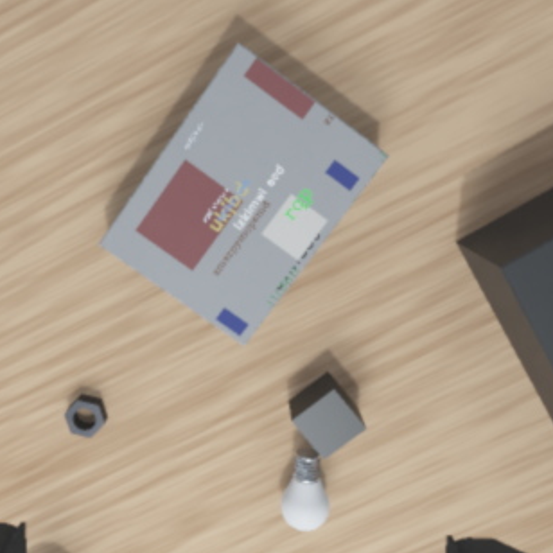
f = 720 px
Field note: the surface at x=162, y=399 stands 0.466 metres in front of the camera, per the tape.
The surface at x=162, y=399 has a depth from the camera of 0.466 metres.
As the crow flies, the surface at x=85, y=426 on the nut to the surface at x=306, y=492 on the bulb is 0.148 metres.
